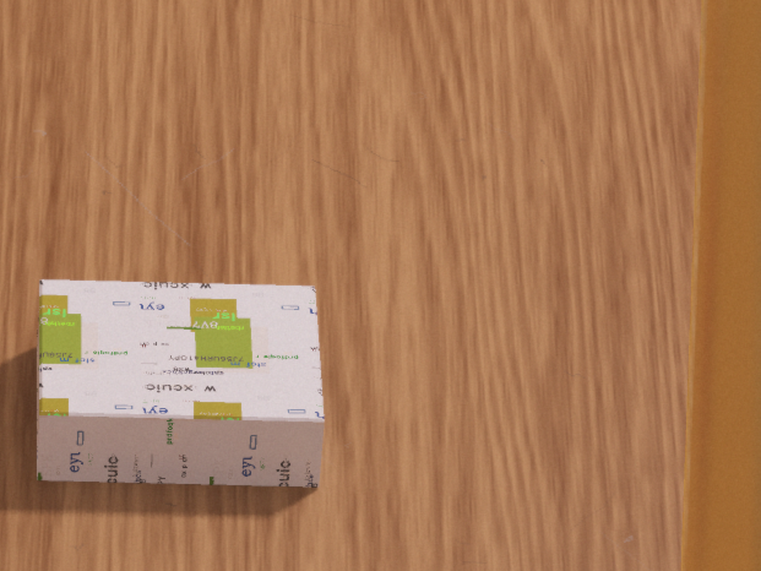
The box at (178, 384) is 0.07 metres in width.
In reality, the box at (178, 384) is 0.07 metres wide.
